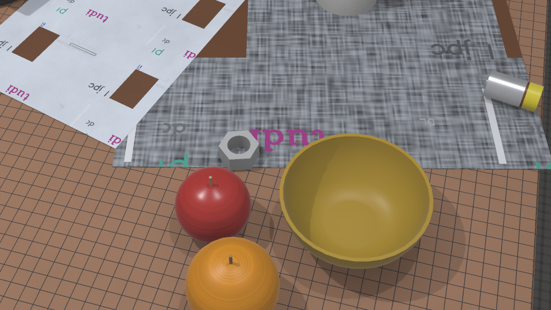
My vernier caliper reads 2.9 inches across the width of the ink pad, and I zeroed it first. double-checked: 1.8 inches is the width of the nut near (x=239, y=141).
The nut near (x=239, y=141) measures 1.8 inches across.
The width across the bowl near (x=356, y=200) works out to 6.1 inches.
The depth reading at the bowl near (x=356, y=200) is 35.1 inches.
